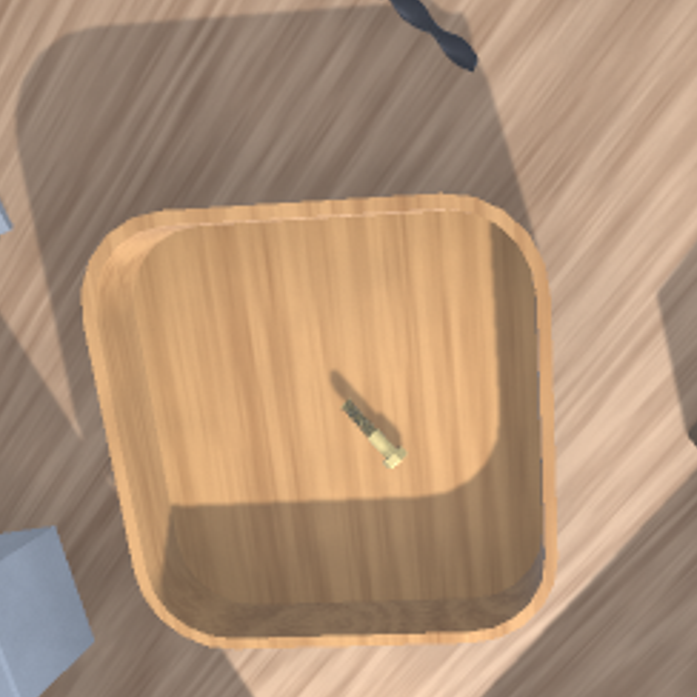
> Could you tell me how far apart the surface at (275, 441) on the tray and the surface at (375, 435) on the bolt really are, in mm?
Roughly 44 mm.
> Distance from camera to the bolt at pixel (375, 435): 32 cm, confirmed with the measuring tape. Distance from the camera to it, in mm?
320 mm.
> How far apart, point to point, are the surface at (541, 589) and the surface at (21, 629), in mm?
Roughly 207 mm.
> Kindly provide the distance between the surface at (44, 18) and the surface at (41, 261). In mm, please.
Roughly 86 mm.
